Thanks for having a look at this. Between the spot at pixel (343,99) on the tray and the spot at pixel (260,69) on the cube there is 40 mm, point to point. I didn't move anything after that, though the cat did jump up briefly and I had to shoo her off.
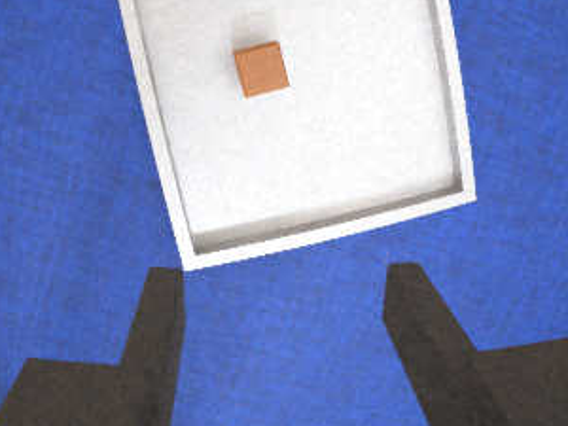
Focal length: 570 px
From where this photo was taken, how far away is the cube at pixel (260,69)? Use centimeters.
19.5 cm
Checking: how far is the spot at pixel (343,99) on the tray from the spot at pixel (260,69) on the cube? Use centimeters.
4 cm
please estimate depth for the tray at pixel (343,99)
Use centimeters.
21.9 cm
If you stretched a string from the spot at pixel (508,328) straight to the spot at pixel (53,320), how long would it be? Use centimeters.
21.3 cm
